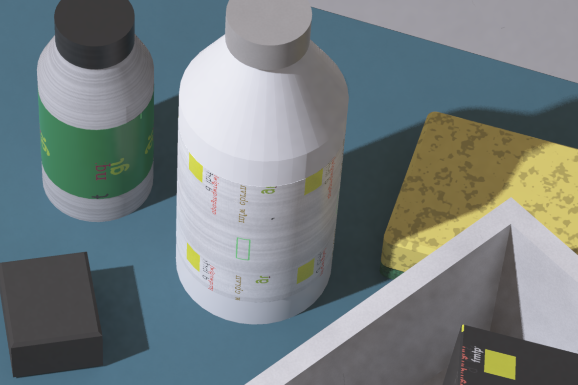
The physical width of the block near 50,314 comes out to 35 millimetres.
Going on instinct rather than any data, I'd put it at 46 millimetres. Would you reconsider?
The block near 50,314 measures 35 millimetres across.
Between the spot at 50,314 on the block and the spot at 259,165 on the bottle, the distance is 108 millimetres.
